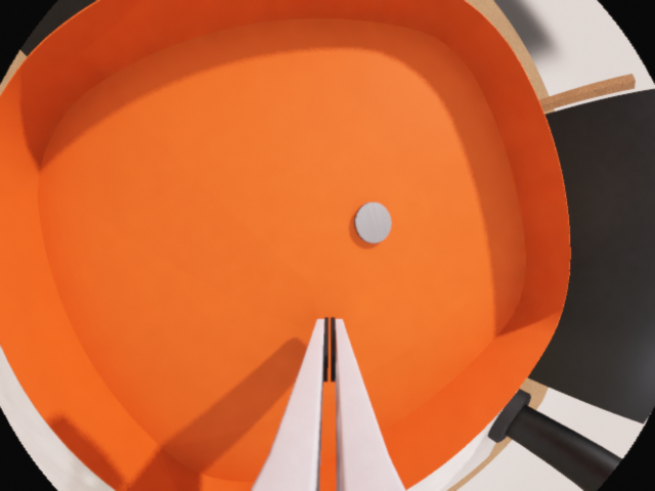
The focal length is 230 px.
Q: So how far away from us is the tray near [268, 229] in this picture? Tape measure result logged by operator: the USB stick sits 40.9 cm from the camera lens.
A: 8.5 cm
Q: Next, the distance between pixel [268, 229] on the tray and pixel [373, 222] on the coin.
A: 4.4 cm
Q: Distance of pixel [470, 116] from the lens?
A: 12.2 cm
